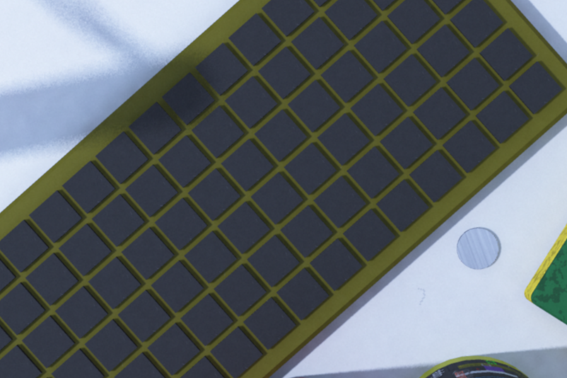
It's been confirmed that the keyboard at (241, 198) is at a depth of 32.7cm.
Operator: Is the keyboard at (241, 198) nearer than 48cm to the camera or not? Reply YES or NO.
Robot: YES
